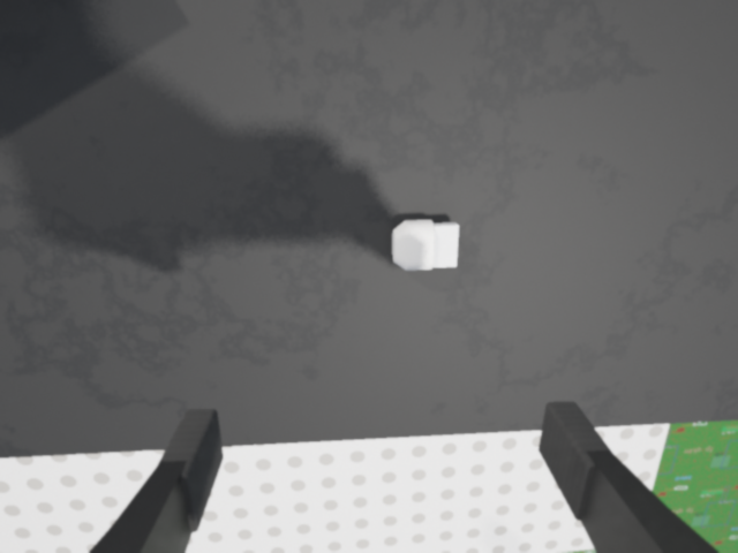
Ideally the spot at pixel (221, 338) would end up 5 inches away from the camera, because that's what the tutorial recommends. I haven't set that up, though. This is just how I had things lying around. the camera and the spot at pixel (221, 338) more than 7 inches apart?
Yep
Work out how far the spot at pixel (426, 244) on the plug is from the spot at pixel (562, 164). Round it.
Going straight from the spot at pixel (426, 244) on the plug to the spot at pixel (562, 164) covers 3 inches.
